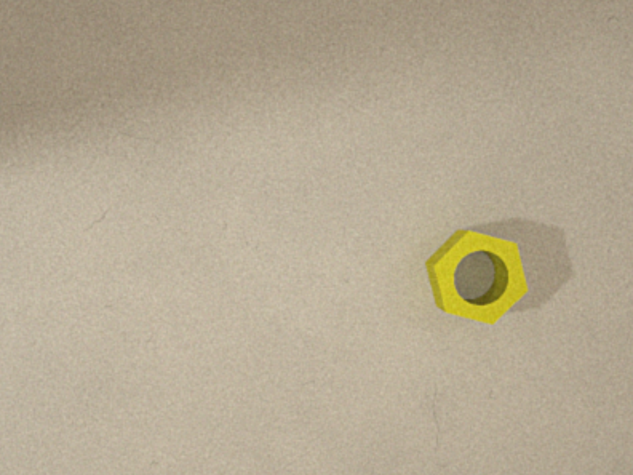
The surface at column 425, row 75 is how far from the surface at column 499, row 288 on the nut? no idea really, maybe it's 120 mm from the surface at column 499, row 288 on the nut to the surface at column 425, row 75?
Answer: Straight line: 105 mm.
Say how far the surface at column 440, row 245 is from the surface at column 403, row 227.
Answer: Straight line: 20 mm.
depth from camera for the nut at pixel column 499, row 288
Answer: About 290 mm from the camera.
